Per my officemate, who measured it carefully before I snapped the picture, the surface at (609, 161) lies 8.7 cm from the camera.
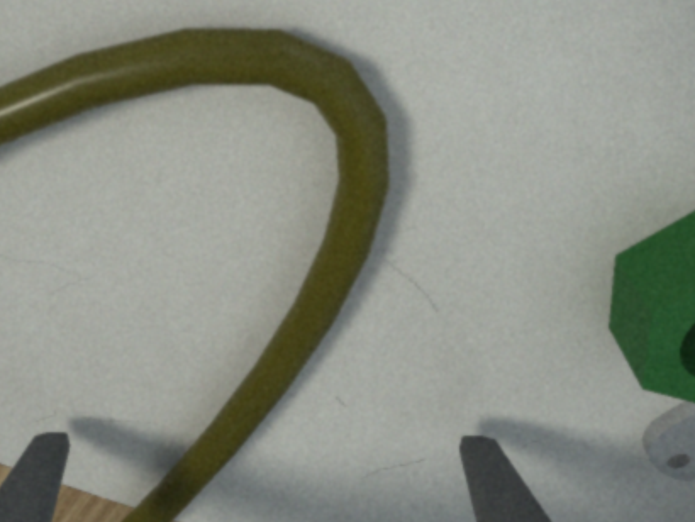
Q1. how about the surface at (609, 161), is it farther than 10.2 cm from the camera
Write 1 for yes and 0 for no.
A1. 0

